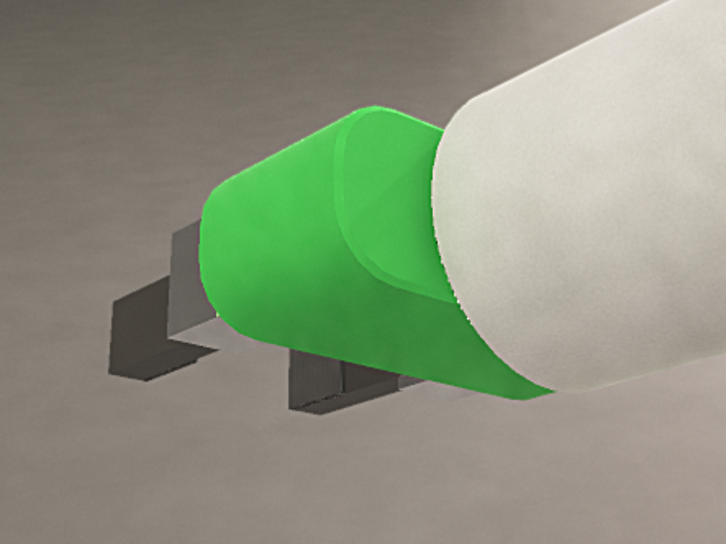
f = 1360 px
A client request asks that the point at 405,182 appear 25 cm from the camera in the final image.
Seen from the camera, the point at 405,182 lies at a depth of 28 cm.
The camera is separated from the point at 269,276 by 29 cm.
